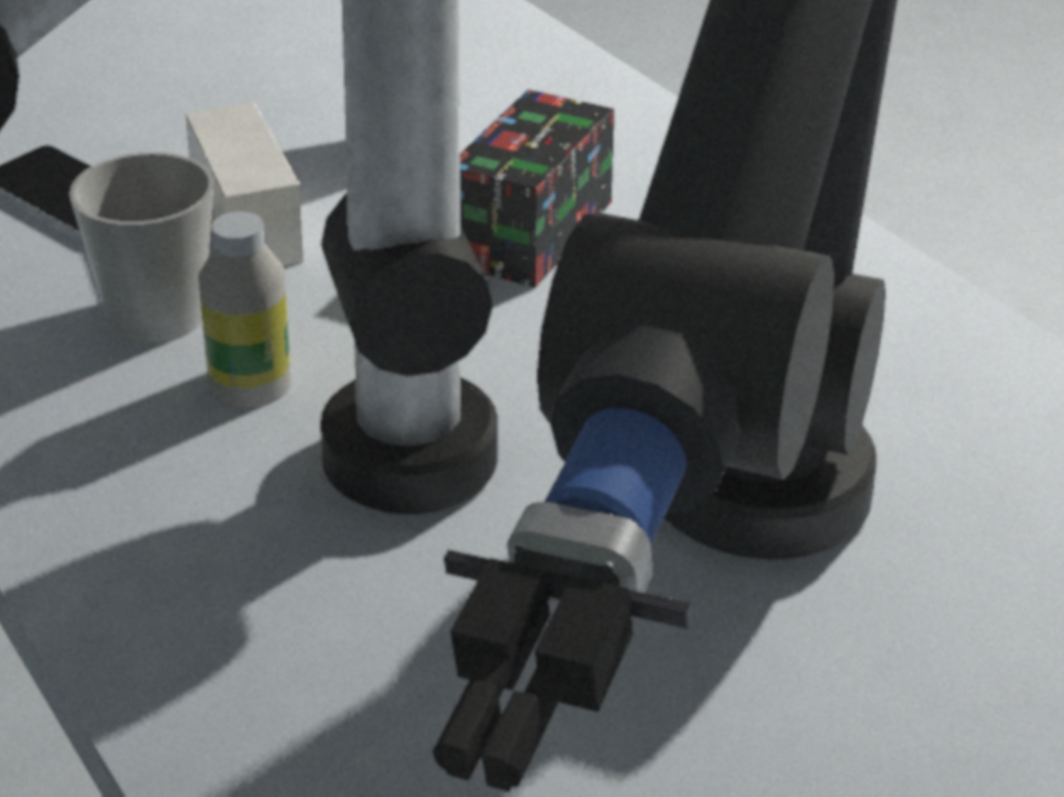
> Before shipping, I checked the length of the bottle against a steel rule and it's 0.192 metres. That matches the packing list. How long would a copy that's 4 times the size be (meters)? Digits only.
0.768
